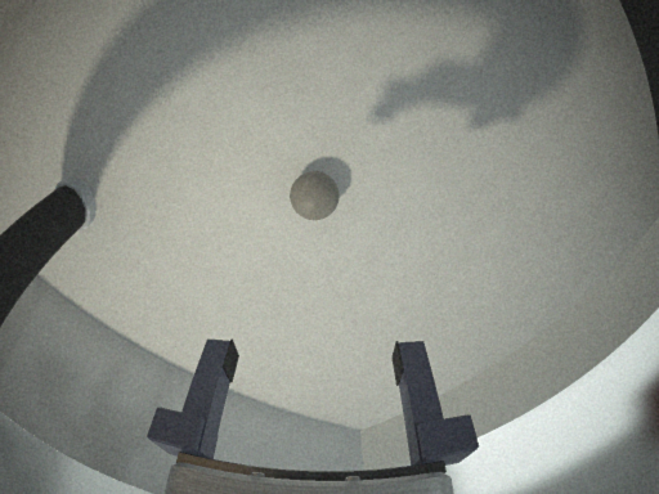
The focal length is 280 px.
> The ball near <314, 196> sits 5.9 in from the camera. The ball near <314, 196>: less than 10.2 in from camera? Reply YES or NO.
YES
